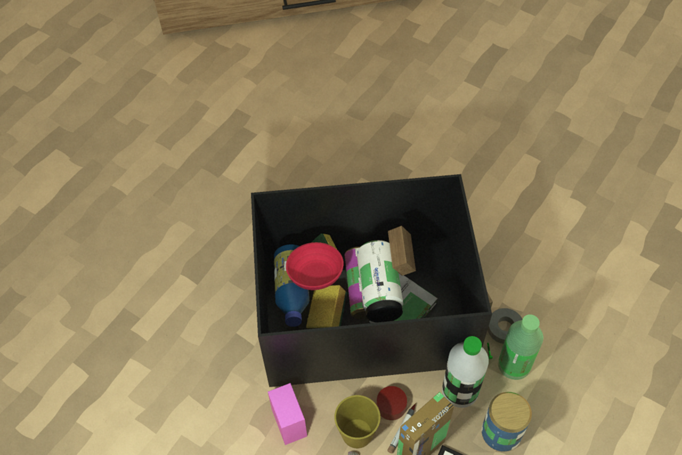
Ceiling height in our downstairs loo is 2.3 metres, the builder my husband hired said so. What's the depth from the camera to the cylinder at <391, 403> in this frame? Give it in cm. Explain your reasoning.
Real span ~ 5.5 cm
Edge pixels: (376, 403), (406, 403)
Span in the image = 406 - 376 = 30 px
Focal length ~ 840 px
Depth = focal length * real span / span in the image = 840 * 5.5 / 30 = 154.0 cm
